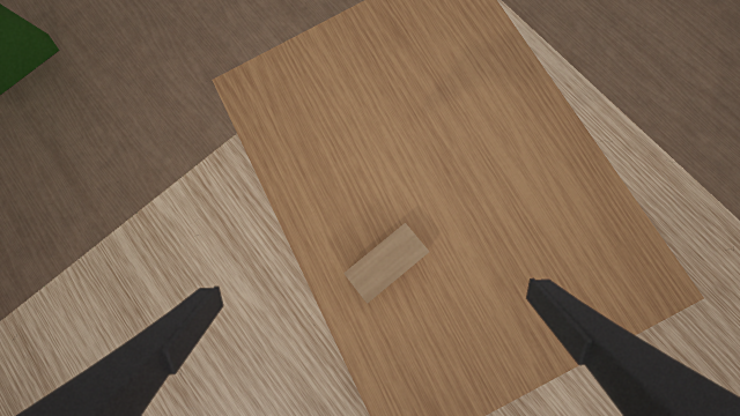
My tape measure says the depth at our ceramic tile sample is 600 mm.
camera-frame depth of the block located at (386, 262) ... 198 mm
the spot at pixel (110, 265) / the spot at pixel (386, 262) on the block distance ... 218 mm
